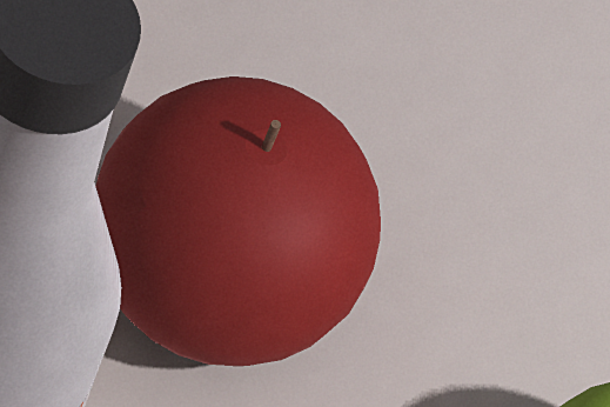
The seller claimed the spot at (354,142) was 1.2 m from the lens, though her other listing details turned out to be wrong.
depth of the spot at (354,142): 0.95 m
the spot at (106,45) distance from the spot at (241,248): 0.2 m
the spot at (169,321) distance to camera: 0.93 m
